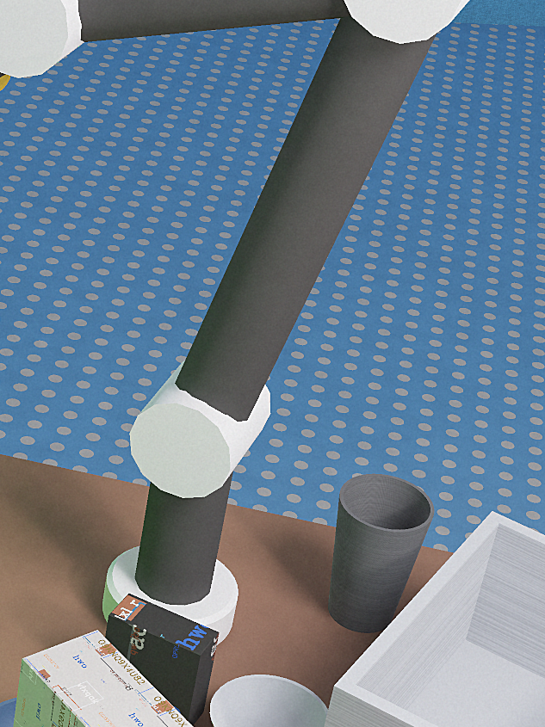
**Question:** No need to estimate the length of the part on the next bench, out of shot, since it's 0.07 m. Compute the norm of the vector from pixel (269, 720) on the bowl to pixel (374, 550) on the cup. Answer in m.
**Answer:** They're about 0.15 m apart.

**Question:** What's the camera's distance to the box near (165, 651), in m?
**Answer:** Roughly 1.37 m from the viewpoint.

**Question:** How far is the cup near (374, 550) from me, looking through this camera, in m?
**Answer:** Roughly 1.47 m from the viewpoint.

